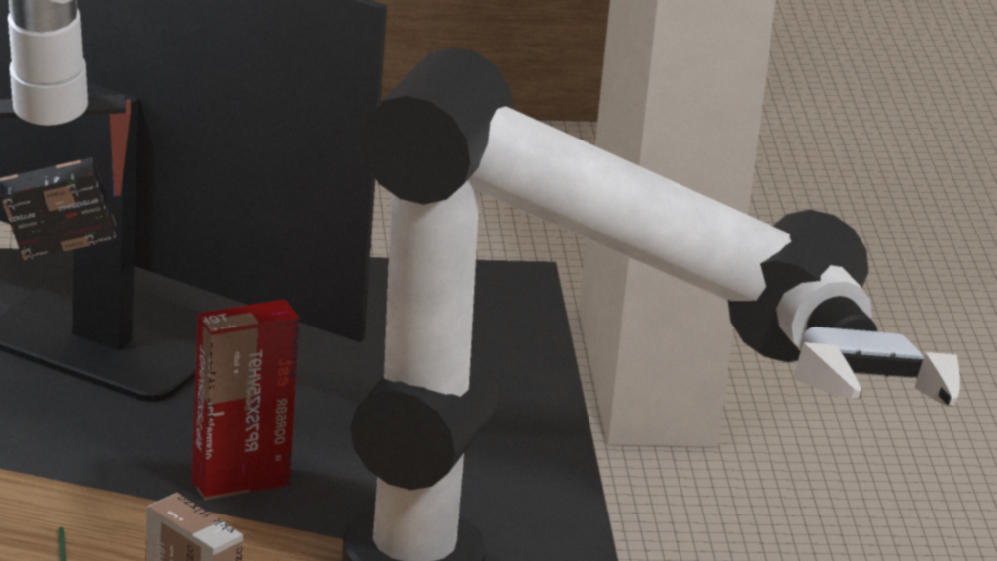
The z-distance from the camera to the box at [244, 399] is 3.24 m.
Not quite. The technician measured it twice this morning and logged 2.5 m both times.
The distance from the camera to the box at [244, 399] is 2.5 m.
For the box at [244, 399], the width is 0.07 m.
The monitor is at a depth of 2.6 m.
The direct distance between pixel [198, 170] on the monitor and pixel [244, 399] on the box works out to 0.2 m.
